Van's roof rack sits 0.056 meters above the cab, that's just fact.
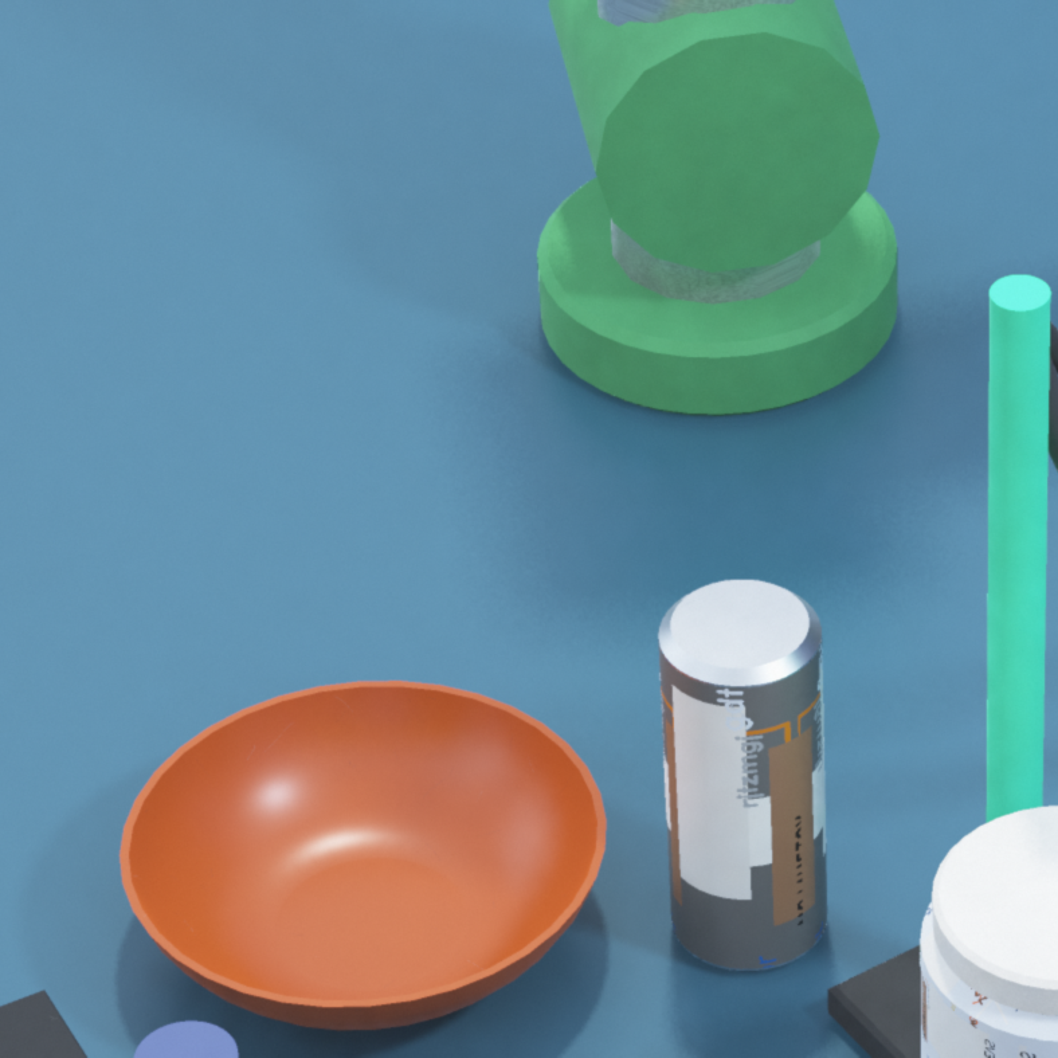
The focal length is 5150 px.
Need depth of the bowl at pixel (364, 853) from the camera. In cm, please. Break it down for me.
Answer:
Actual size ≈ 16.1 cm
Edges: (120, 855), (602, 855)
Apparent size = 602 − 120 = 482 px
Depth = focal length × actual size / apparent size = 5150 × 16.1 / 482 = 172.0 cm
